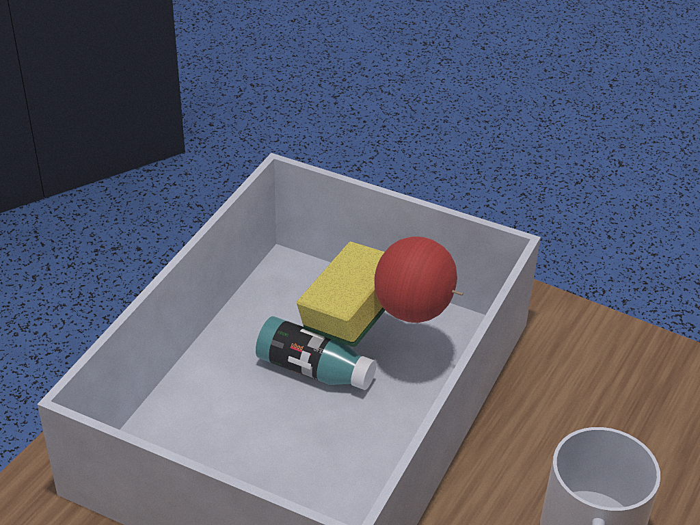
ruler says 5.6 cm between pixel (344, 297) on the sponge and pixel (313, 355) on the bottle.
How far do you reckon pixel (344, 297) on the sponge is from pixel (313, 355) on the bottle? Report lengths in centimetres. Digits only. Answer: 5.6
